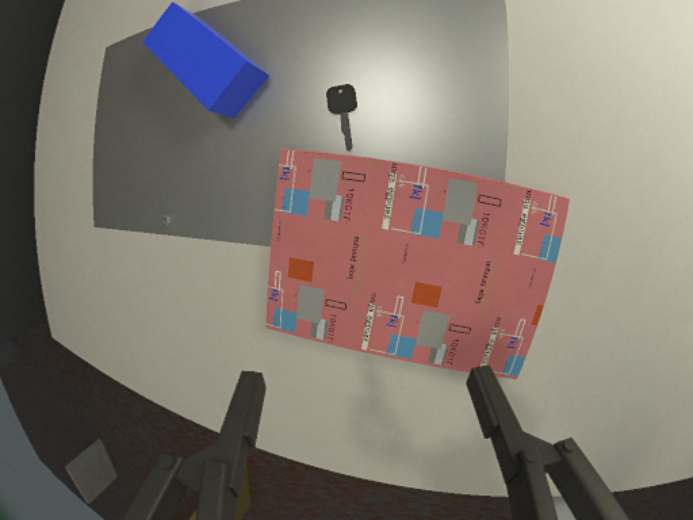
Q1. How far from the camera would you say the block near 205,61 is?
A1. The block near 205,61 sits about 21.7cm away.

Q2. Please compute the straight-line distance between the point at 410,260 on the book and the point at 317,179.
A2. The distance is about 9.7cm.

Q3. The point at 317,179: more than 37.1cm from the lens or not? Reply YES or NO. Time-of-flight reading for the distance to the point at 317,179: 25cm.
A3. NO

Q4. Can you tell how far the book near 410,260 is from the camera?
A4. It's 24.8cm away.

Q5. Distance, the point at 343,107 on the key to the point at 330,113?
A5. Straight line: 1.2cm.

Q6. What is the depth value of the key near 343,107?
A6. Depth: 24cm.

